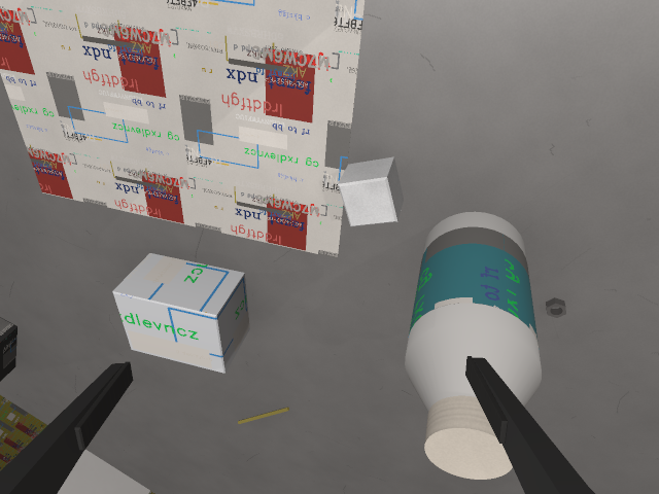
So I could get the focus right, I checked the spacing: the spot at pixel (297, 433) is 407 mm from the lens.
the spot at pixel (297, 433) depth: 407 mm
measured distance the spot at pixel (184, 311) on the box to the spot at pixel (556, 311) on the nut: 217 mm
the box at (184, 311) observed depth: 279 mm
